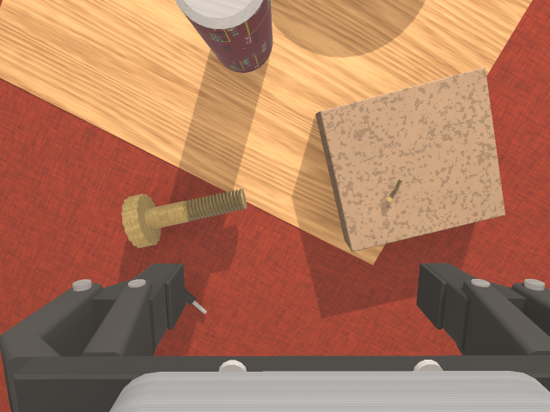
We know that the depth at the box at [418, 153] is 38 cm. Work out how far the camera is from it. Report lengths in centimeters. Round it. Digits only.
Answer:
38
